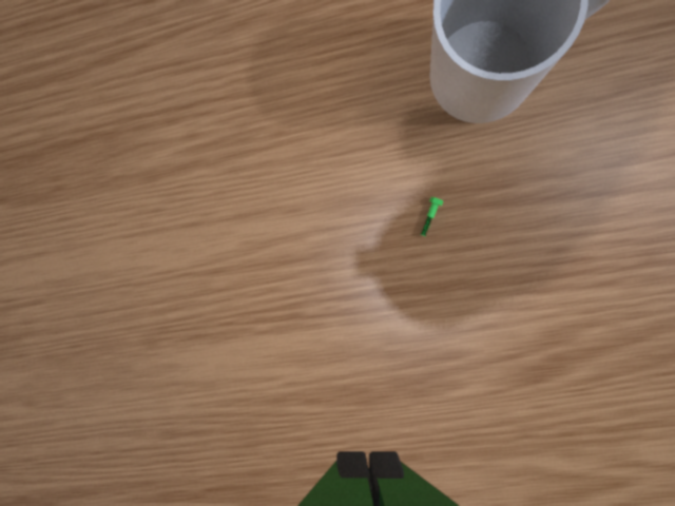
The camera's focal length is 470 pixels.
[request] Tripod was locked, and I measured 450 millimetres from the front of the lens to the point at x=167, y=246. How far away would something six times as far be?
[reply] 2700 millimetres.
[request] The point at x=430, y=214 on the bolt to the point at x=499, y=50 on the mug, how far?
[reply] 142 millimetres.
